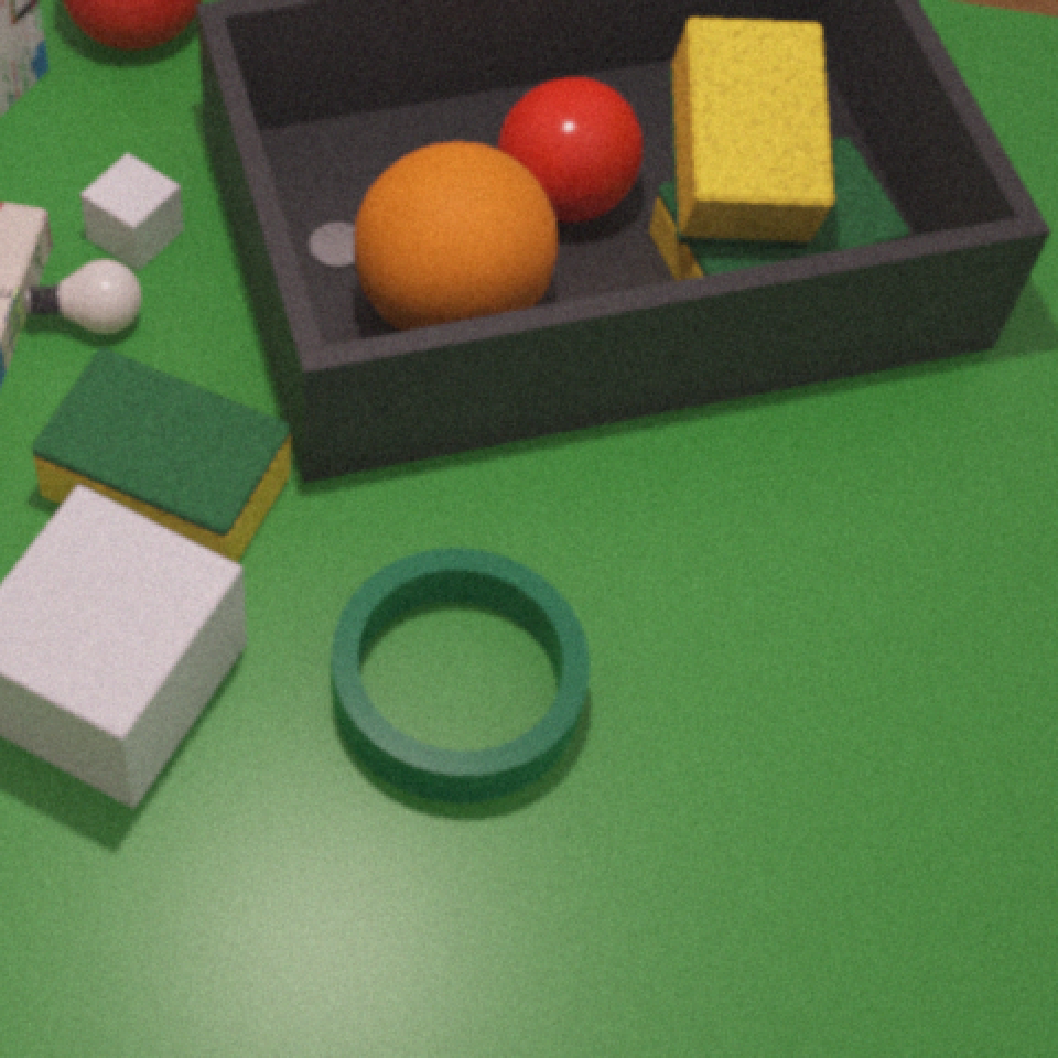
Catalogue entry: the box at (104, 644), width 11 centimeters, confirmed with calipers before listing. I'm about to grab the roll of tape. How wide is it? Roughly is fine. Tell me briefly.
12 centimeters wide.

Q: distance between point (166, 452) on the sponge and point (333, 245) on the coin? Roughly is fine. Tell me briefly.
19 centimeters

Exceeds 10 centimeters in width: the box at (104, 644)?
Yes

